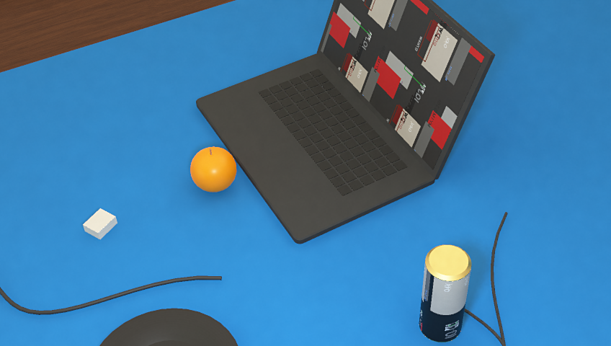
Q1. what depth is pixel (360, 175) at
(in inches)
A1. approx. 50.6in

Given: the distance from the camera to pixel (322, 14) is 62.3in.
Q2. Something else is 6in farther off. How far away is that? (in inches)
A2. 68.3in

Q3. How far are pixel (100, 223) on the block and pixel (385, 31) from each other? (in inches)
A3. approx. 19.9in

